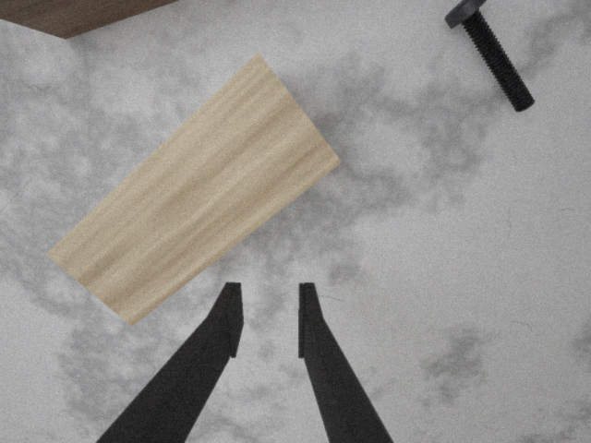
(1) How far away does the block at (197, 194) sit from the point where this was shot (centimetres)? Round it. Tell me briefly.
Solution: The distance between the lens and the block at (197, 194) is 10 cm.
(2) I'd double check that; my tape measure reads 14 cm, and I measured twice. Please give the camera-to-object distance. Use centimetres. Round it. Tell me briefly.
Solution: The range from the camera to the block at (197, 194) is 14 cm.
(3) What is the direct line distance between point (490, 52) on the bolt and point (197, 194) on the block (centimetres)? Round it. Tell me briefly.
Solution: Point (490, 52) on the bolt and point (197, 194) on the block are 18 cm apart.
